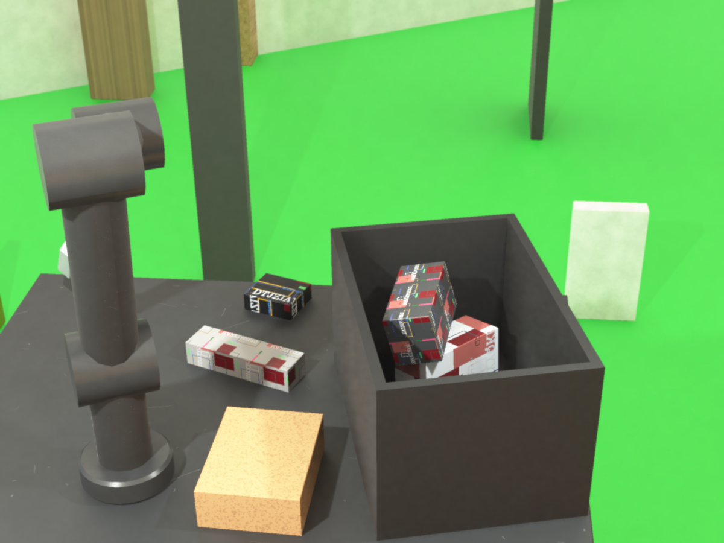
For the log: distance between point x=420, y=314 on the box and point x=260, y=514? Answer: about 0.3 m
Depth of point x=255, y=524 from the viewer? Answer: about 1.4 m
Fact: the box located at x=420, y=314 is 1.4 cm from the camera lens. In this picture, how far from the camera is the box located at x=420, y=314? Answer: 1.4 cm can't be right. It looks like about 1.4 m.
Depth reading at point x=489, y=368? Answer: about 1.6 m
